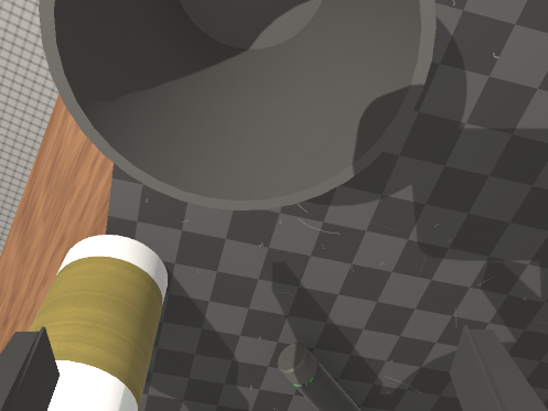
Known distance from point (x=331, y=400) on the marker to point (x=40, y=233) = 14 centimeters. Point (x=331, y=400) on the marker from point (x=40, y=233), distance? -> According to the information above, 14 centimeters.
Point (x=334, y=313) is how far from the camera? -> 22.8 centimeters from the camera.
